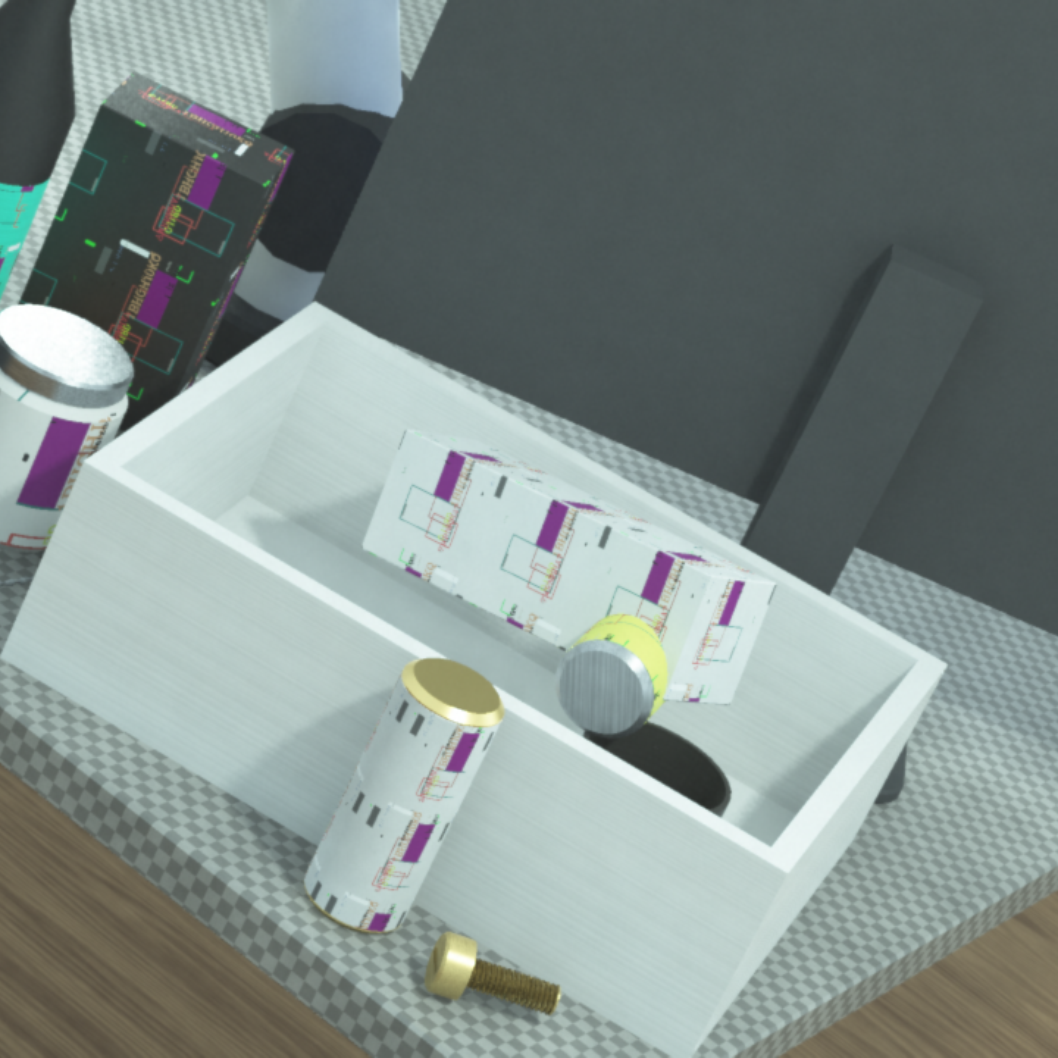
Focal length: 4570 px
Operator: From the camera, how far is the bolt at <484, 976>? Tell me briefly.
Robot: Looks like 2.19 meters.
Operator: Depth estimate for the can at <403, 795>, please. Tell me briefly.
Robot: 2.17 meters, roughly.
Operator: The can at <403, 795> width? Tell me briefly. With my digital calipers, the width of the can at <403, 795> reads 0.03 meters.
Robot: 0.03 meters wide.
